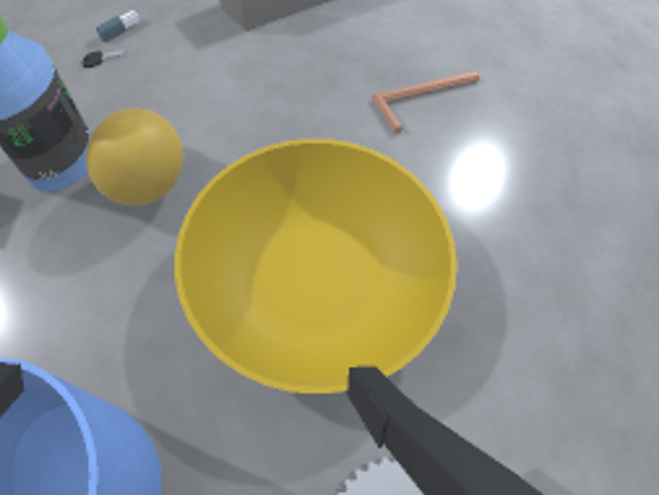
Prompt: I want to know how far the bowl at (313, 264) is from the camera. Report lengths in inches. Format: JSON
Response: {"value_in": 9.7}

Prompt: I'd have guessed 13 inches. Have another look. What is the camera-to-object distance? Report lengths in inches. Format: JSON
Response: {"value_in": 9.7}

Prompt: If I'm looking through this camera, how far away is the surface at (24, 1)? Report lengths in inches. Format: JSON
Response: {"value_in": 15.4}

